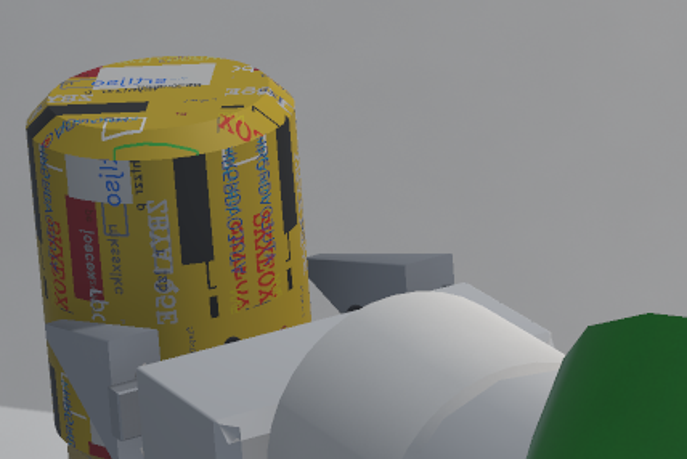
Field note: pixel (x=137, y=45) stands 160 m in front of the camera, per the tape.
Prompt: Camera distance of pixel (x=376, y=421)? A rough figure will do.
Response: Close to 118 cm.

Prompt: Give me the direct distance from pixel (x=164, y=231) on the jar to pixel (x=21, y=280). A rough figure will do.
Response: Roughly 32 cm in a straight line.

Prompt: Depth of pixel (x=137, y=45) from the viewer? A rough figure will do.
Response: Roughly 165 cm. The 160 m figure must have the wrong number or unit.

